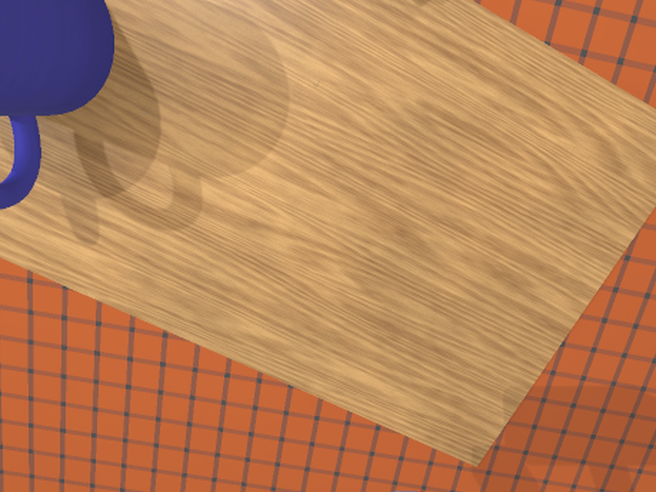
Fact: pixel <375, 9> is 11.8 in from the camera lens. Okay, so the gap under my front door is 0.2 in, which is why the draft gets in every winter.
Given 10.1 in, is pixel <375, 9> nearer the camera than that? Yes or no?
no
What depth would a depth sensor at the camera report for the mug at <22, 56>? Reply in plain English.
The distance from the camera to the mug at <22, 56> is 9.4 in.
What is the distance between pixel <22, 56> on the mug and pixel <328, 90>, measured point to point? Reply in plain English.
Measured in 3D, the distance from pixel <22, 56> on the mug to pixel <328, 90> is 6 in.
